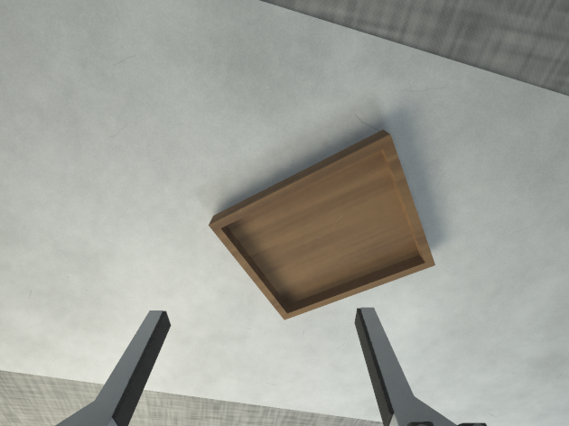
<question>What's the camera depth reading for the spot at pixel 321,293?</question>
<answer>17.6 centimeters</answer>
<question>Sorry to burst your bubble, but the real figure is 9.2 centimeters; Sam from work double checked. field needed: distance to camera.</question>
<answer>9.2 centimeters</answer>
